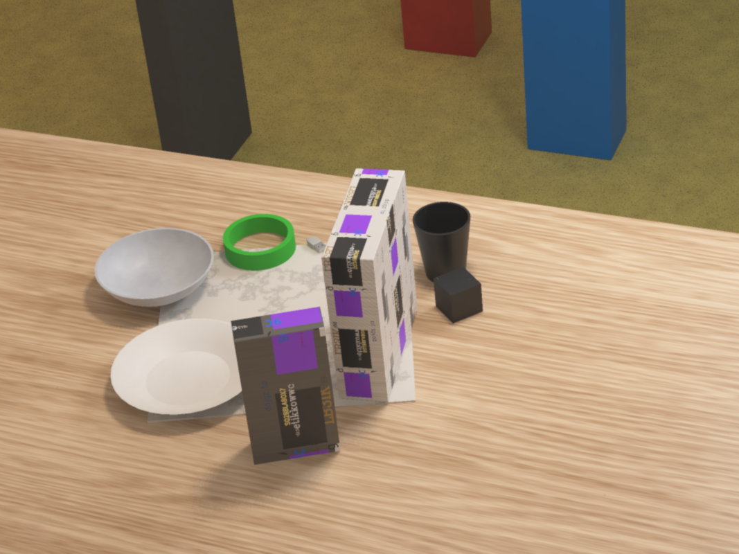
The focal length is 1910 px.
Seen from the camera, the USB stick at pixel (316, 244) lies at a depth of 2.42 m.
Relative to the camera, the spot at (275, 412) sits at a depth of 2.07 m.
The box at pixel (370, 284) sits 2.07 m from the camera.
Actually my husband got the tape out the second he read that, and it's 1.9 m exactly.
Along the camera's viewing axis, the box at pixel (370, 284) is 1.9 m out.
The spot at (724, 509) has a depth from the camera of 1.82 m.
